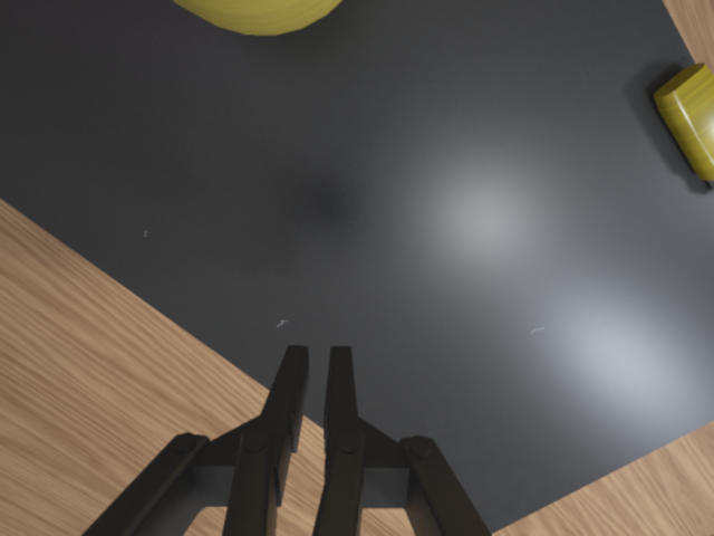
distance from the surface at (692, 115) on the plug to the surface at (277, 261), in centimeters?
15.9 cm.

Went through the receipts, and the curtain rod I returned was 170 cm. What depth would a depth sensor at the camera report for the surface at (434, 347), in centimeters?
17.3 cm.

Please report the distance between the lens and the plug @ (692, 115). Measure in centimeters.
12.2 cm.

